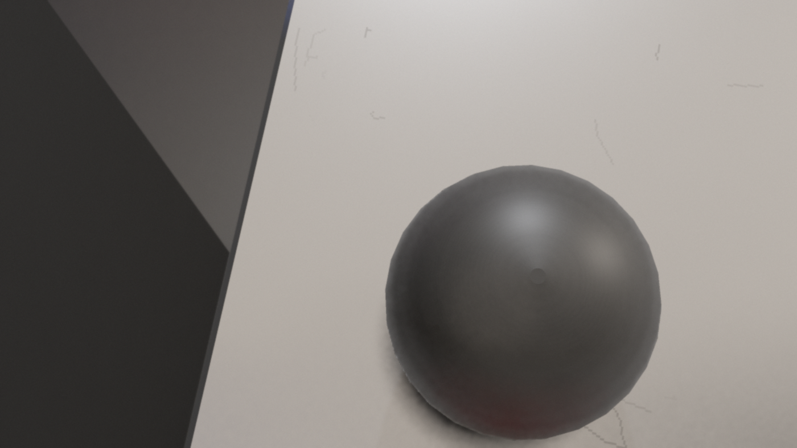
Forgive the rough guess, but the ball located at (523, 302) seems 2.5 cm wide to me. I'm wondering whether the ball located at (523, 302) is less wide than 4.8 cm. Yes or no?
No.

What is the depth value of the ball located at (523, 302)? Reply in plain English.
The distance between the lens and the ball located at (523, 302) is 23.7 cm.

